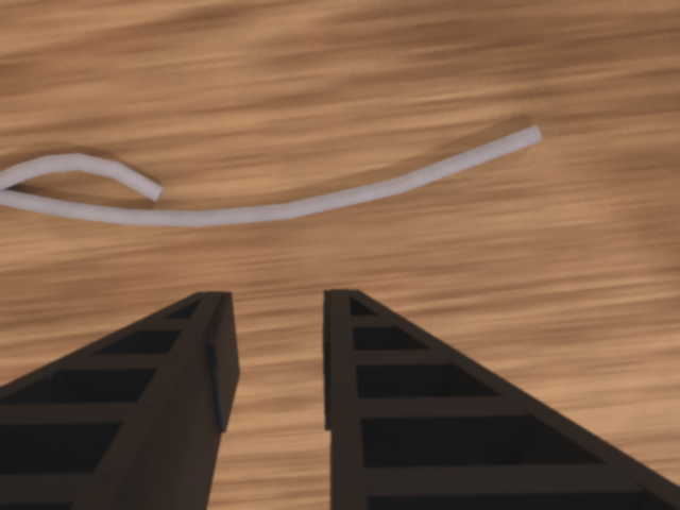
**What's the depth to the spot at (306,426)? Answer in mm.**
218mm

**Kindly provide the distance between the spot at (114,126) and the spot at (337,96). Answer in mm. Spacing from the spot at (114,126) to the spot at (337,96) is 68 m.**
It looks closer to 68mm, so I'd double-check that 68 m.

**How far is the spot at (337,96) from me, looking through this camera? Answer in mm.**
161mm

